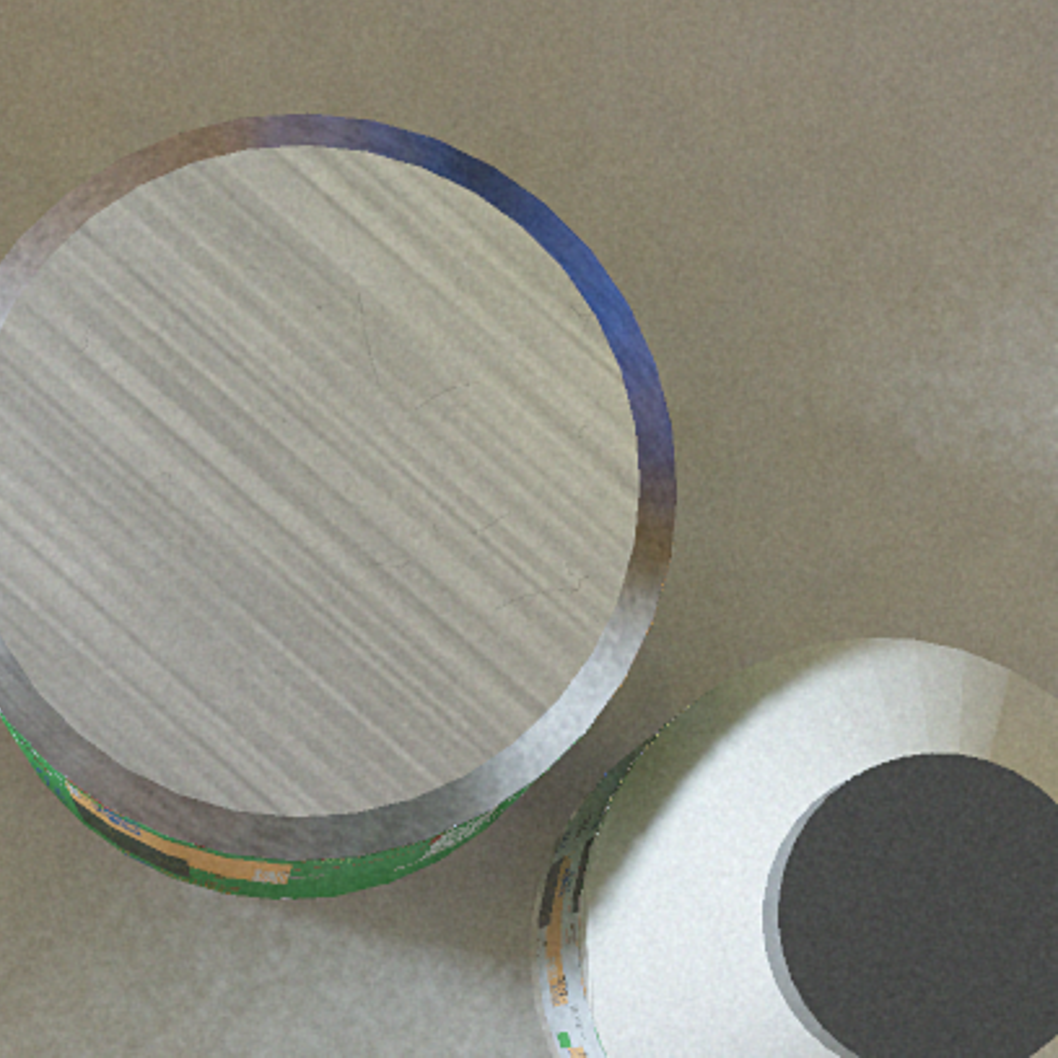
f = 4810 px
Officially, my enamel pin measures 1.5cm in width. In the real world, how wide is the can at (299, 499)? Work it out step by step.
Distance from the camera: about 47.2 cm
Opposite edges: (30, 758), (563, 224)
Size in pixels = sqrt((563 - 30)^2 + (758 - 224)^2) = 754 px
Actual size = distance from the camera * size in pixels / focal length = 47.2 * 754 / 4810 = 7.4 cm
